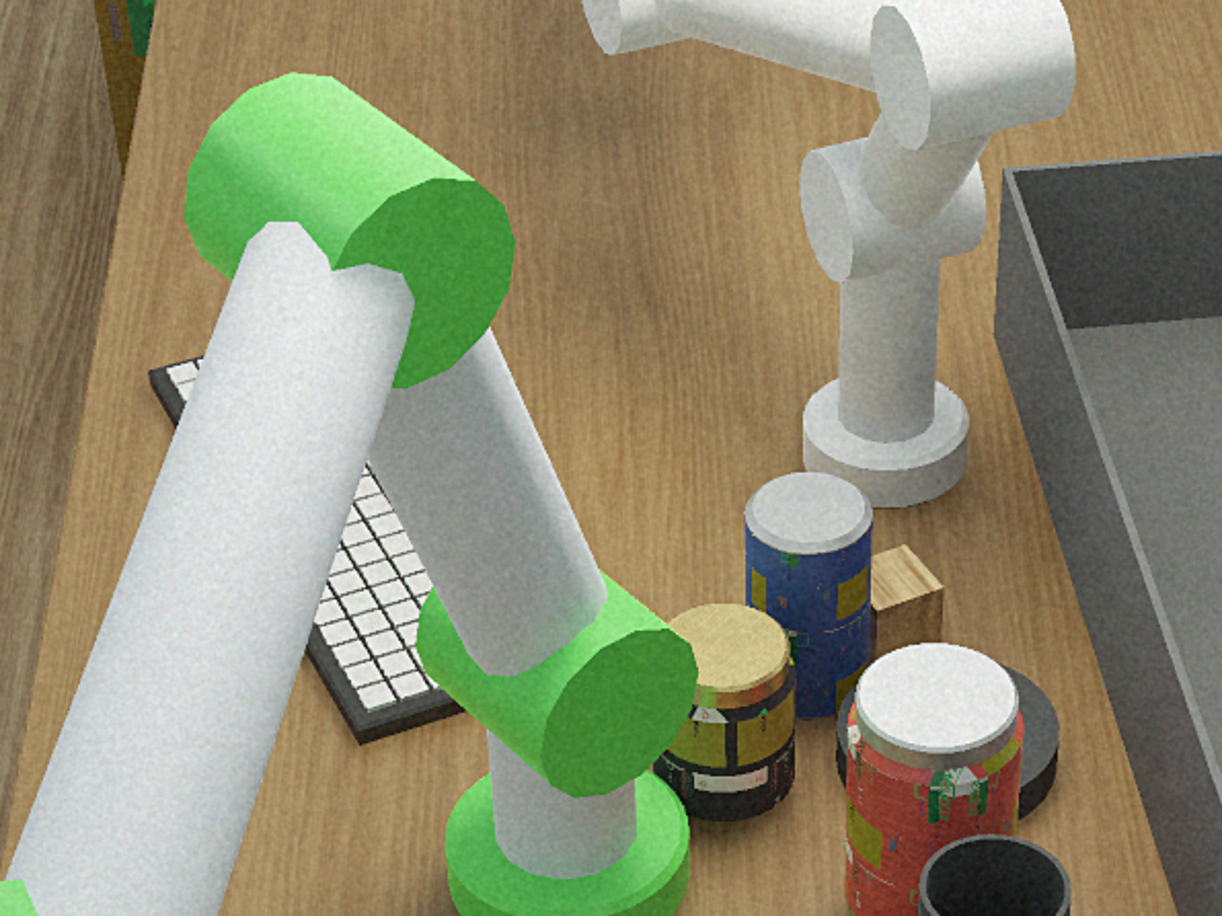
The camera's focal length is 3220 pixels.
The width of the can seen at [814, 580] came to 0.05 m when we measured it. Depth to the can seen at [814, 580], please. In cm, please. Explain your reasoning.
Real size = 5.0 cm, as given
Opposite edges: (746, 595), (869, 595)
Size in the image = 869 - 746 = 123 px
Distance = focal length × real size / size in the image = 3220 × 5.0 / 123 = 130.9 cm
